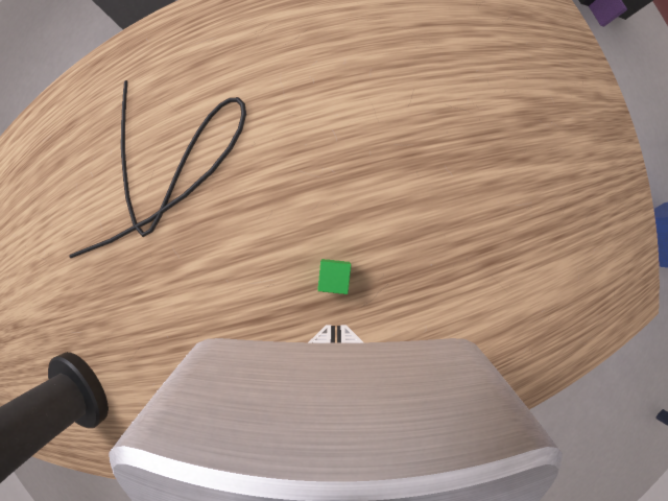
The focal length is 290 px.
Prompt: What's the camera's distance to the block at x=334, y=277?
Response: Approximately 7.6 in.

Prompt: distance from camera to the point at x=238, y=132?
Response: That's 8 in.

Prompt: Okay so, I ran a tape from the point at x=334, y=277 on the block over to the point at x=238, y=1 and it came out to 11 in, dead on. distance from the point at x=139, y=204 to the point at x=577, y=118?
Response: Straight line: 17.3 in.

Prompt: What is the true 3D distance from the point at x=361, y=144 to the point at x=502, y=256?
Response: 5.8 in

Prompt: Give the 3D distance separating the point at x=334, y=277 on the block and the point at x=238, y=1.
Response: 11 in

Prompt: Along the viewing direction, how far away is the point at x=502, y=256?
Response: The camera is 8.6 in from the point at x=502, y=256.

